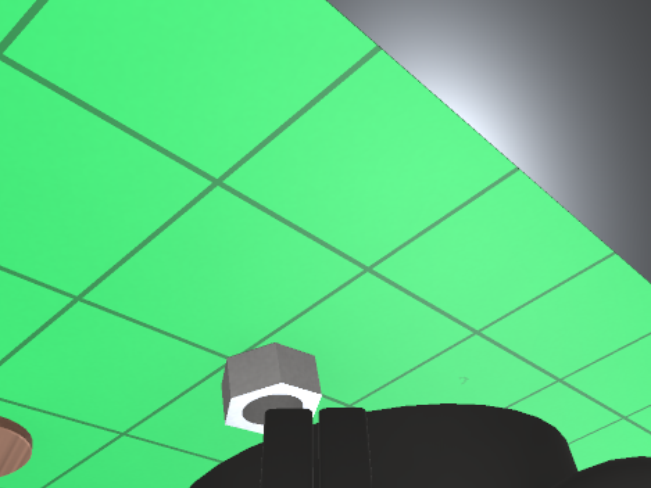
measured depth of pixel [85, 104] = 77 mm
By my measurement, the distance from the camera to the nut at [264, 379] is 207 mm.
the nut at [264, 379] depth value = 207 mm
